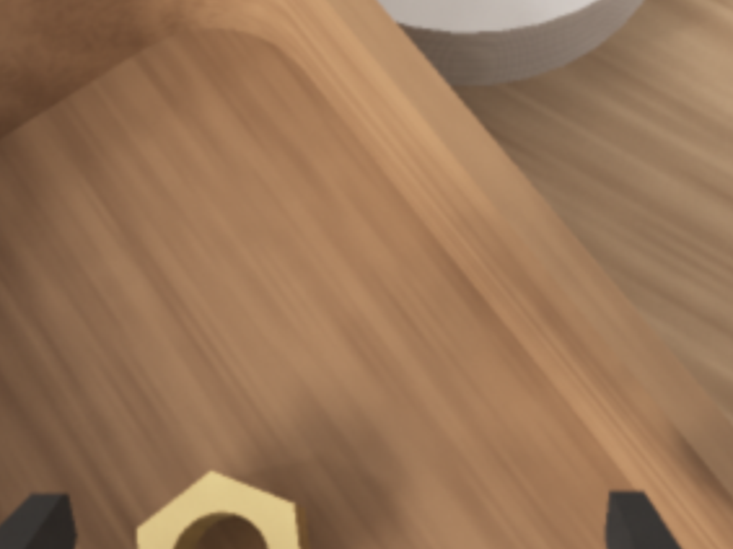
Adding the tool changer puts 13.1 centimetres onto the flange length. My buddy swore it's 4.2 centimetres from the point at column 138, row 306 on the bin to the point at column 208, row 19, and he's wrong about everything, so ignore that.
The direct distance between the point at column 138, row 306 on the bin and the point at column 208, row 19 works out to 7.6 centimetres.
